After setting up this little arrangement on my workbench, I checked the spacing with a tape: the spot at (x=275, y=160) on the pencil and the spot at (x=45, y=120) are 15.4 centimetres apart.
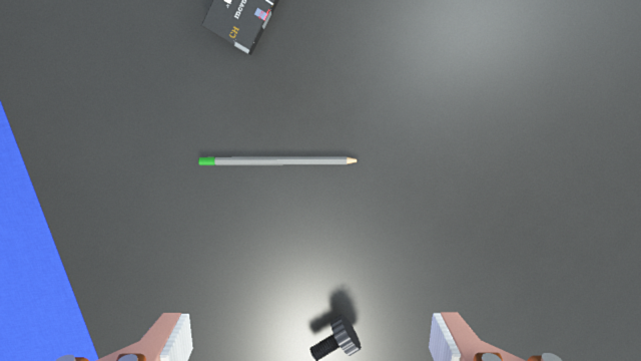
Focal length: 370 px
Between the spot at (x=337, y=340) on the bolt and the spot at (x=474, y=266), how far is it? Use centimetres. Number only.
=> 12.3
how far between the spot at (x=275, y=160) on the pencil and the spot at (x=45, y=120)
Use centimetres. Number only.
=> 15.4
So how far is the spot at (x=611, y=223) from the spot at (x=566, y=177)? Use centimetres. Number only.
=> 5.8
